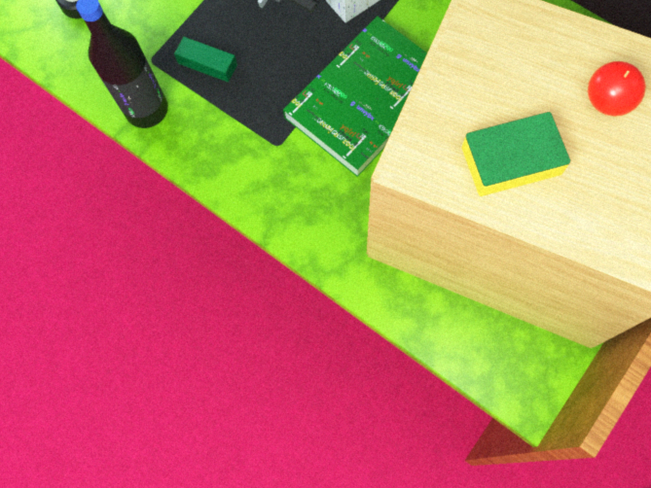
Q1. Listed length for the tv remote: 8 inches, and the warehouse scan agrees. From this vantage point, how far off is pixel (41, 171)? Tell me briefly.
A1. About 81 inches.

